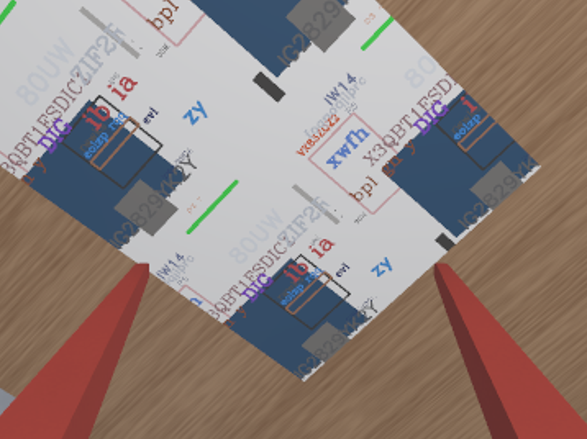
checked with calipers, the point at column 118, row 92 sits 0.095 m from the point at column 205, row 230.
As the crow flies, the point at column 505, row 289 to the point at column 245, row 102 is 0.207 m.
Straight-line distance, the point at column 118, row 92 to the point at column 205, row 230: 0.095 m.
